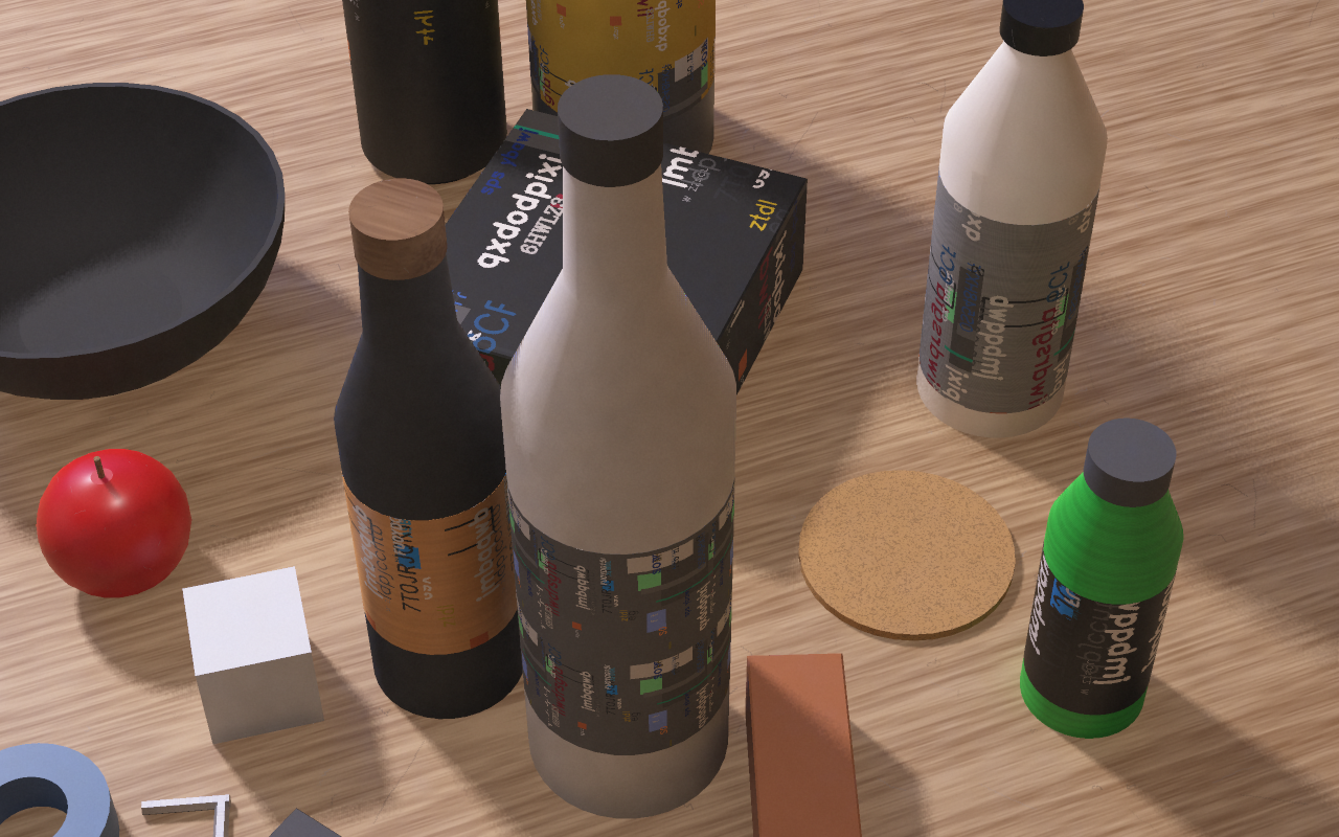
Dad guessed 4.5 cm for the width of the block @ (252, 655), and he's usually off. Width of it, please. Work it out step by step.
Depth ≈ 83.0 cm
Edge pixels: (193, 667), (308, 644)
Size in pixels = √((308 - 193)² + (667 - 644)²) = 117 px
Focal length ≈ 2250 px
Real size = depth × size in pixels / focal length = 83.0 × 117 / 2250 = 4.3 cm
